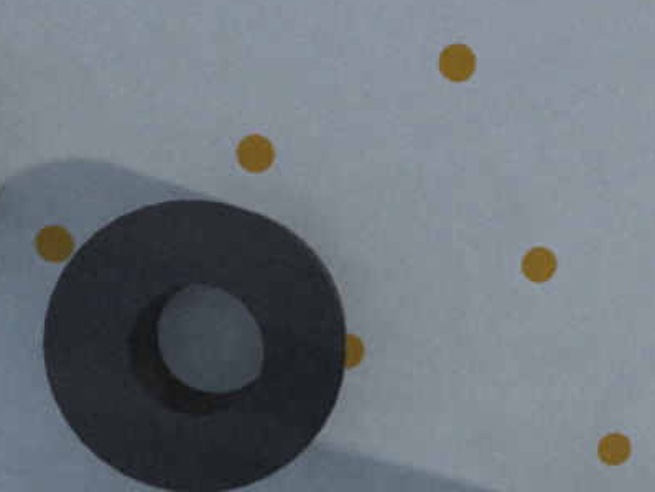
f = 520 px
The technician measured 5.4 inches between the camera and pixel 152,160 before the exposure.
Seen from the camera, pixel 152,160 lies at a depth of 5.4 inches.
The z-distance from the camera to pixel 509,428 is 5.3 inches.
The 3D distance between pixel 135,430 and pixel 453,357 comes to 3.1 inches.
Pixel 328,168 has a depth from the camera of 5.3 inches.
